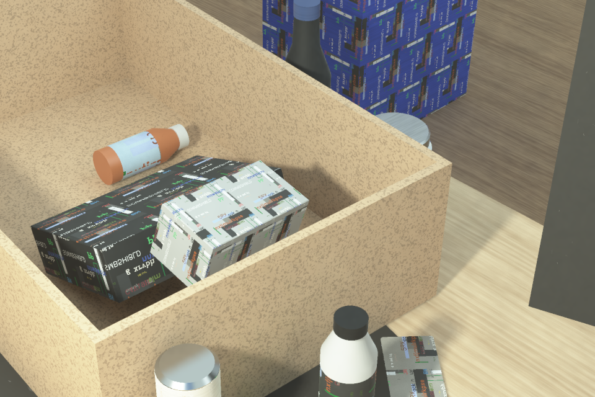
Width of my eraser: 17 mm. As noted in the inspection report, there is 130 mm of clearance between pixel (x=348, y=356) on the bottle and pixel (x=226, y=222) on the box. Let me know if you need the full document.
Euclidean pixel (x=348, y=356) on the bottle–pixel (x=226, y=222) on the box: 130 mm
